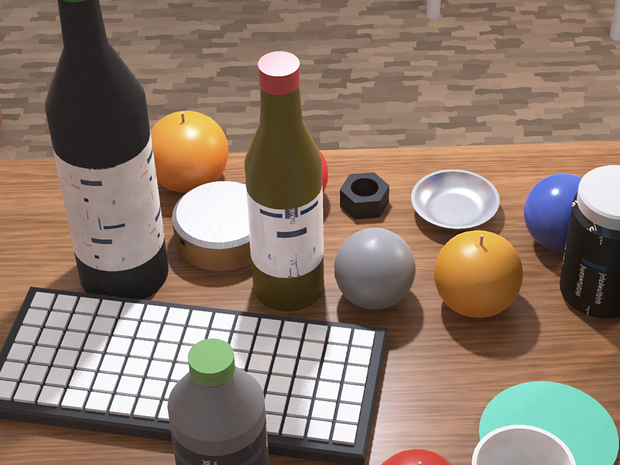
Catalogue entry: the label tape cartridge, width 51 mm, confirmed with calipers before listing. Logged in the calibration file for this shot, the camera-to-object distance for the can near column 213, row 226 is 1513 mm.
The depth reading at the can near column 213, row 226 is 1513 mm.
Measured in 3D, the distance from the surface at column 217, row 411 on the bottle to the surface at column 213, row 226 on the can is 390 mm.
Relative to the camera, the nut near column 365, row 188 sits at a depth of 1610 mm.
